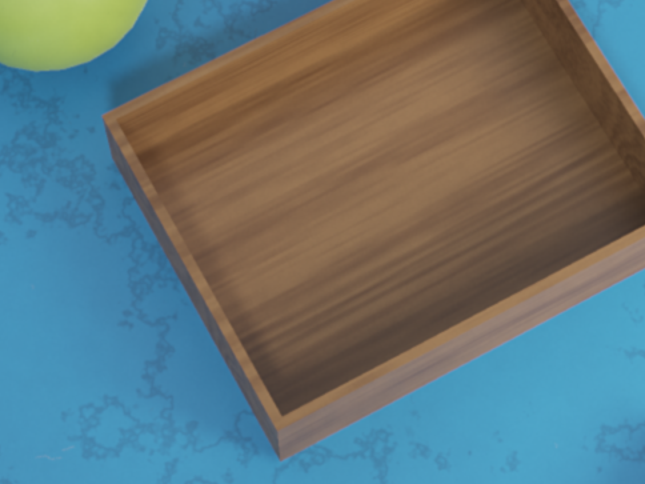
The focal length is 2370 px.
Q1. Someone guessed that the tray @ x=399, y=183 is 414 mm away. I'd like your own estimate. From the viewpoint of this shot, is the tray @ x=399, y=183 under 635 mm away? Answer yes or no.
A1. No.

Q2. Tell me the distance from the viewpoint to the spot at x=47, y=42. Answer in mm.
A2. 745 mm.

